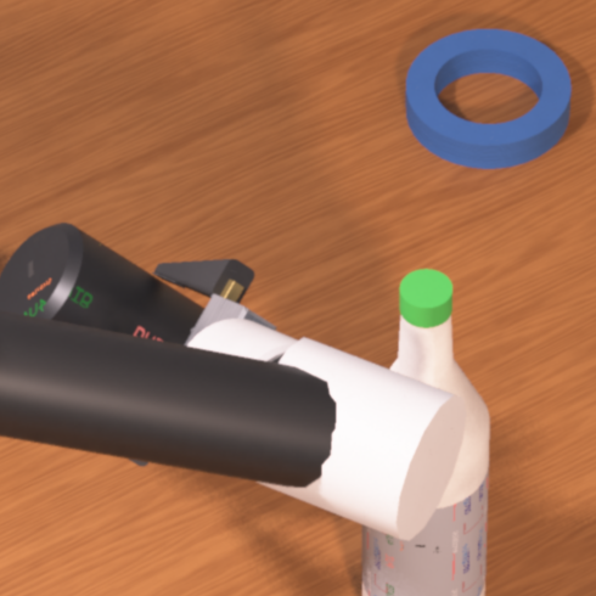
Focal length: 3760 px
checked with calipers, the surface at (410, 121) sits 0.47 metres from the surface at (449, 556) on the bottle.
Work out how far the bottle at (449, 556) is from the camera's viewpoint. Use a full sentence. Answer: The bottle at (449, 556) is at a depth of 2.23 metres.
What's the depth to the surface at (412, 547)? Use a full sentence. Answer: The surface at (412, 547) has a depth from the camera of 2.22 metres.
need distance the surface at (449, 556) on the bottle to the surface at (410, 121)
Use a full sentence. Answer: A string stretched from the surface at (449, 556) on the bottle to the surface at (410, 121) would measure 0.47 metres.
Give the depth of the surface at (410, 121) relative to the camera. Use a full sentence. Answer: The range from the camera to the surface at (410, 121) is 2.61 metres.
